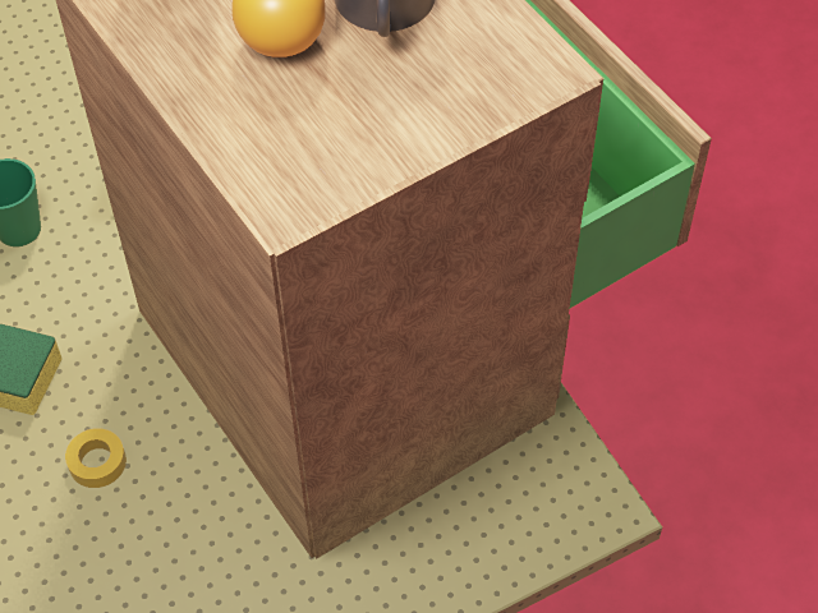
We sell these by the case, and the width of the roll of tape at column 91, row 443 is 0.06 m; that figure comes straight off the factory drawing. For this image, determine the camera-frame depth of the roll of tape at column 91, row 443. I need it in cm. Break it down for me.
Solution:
True span ≈ 6.0 cm, as given
Edges: (68, 467), (123, 448)
Span in pixels = √((123 - 68)² + (467 - 448)²) = 58 px
Focal length ≈ 1550 px
Distance = focal length · true span / span in pixels = 1550 · 6.0 / 58 = 160.3 cm
